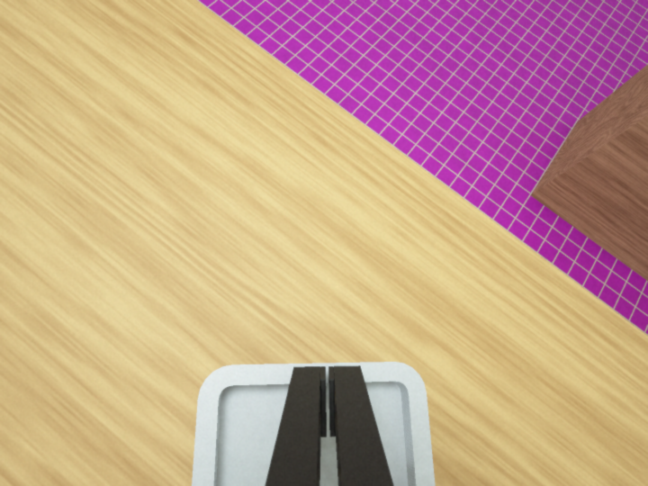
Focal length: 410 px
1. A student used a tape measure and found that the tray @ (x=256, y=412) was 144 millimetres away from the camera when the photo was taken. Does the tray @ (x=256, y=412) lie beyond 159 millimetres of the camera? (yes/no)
no
